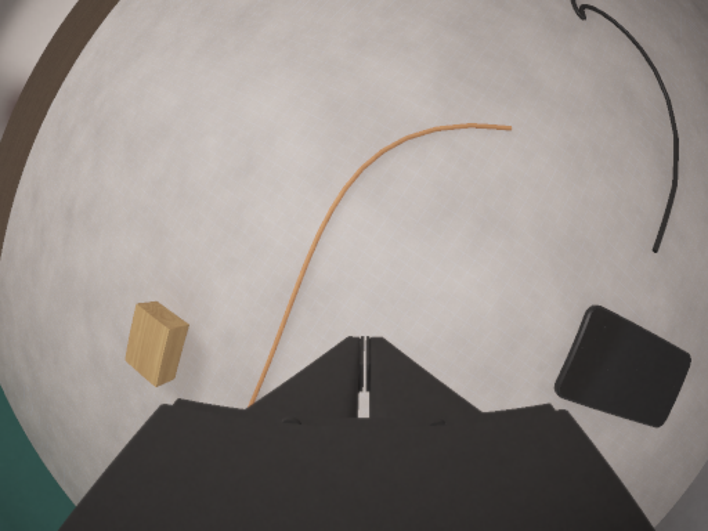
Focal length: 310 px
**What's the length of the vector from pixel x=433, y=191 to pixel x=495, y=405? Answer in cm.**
roughly 15.7cm

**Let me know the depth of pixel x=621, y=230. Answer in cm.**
roughly 17.8cm

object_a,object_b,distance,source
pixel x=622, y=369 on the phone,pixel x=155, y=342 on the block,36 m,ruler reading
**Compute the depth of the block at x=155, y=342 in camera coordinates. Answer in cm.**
roughly 20.8cm

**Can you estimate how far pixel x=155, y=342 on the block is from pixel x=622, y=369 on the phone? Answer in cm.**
I think there's been a mix-up: it looks like 36.5cm, not 36 m.

